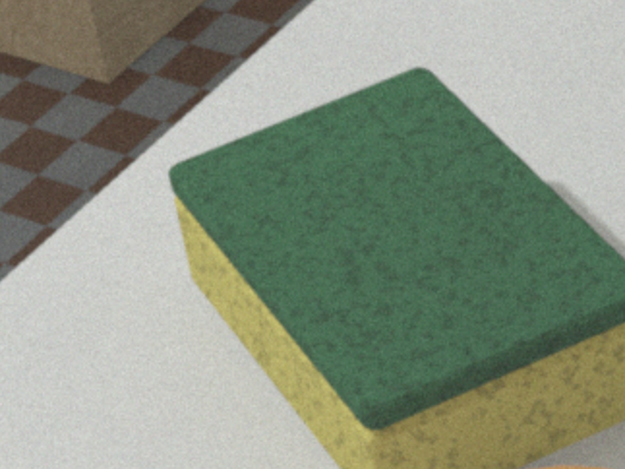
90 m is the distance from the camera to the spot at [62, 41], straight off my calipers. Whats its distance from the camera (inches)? That 90 m doesn't fit this picture. I'd estimate 90.1 inches.
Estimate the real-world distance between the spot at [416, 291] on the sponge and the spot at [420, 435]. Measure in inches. Roughly 1.2 inches
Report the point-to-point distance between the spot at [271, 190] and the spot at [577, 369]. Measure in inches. Roughly 3.1 inches
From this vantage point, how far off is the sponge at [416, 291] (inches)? Roughly 20 inches
